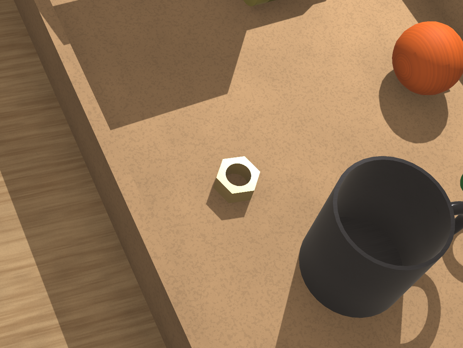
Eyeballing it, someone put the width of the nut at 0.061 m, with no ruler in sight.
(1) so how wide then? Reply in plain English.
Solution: I'd put it at 0.032 m.
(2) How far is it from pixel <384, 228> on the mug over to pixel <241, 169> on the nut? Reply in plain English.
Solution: I get 0.126 m.
